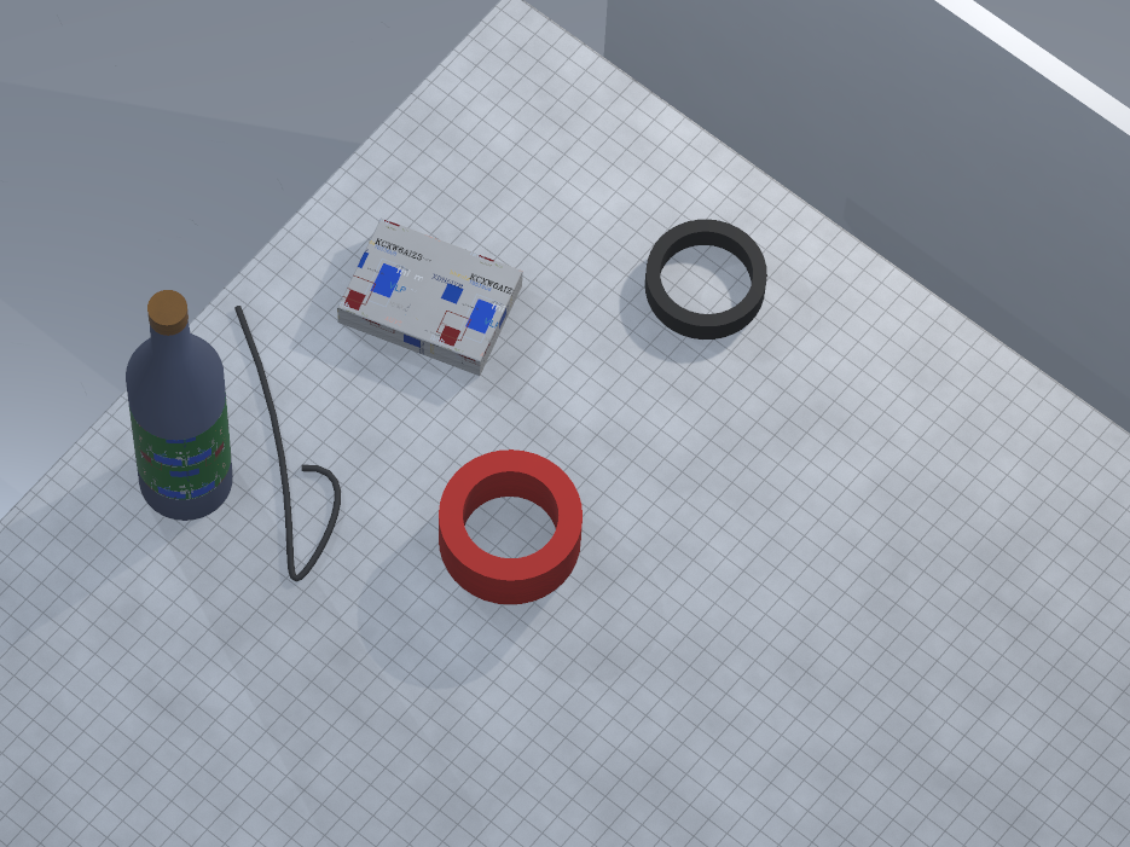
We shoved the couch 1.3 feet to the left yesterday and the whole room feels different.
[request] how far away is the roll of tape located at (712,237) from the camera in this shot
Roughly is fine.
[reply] Approximately 13 feet.
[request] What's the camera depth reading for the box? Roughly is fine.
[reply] Approximately 13 feet.
